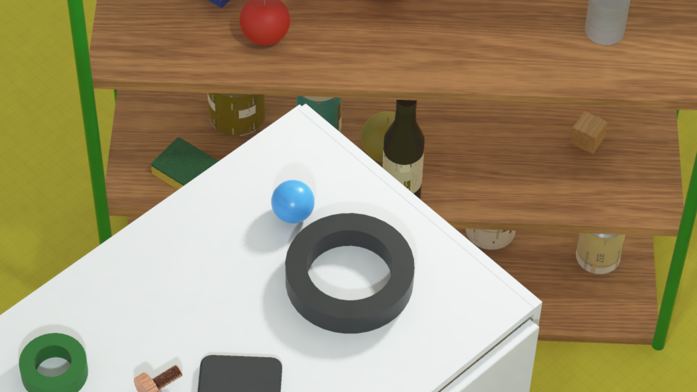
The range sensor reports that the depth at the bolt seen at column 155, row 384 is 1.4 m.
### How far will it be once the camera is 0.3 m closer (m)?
1.1

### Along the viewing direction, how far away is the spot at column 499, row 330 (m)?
1.46

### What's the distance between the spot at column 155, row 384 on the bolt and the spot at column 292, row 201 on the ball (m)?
0.17

